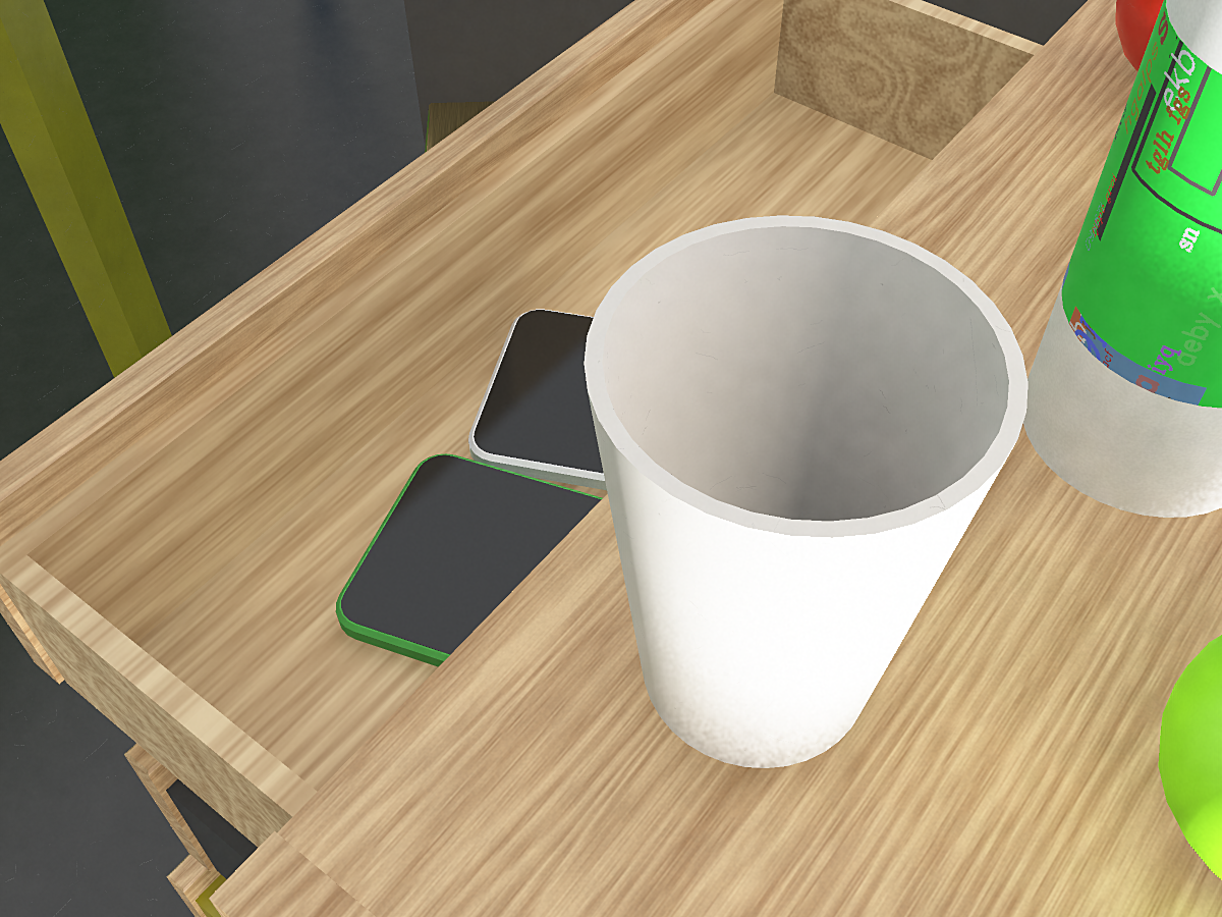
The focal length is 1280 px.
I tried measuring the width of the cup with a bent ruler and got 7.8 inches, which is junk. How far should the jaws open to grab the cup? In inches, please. 2.7 inches
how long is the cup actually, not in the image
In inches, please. 3.9 inches
